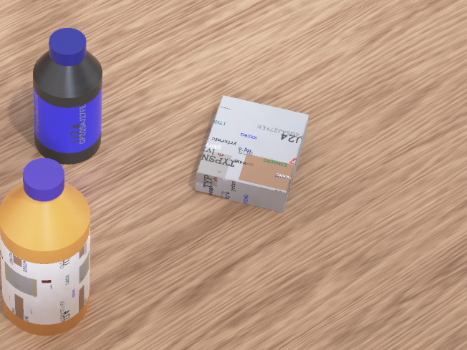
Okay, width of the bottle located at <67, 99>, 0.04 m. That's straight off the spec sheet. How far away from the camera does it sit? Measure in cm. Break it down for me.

Real span: about 4.0 cm (from the question)
Edges: (34, 96), (101, 96)
Apparent span = 101 - 34 = 67 px
Focal length: about 1760 px
Distance from the camera = focal length * real span / apparent span = 1760 * 4.0 / 67 = 105.1 cm
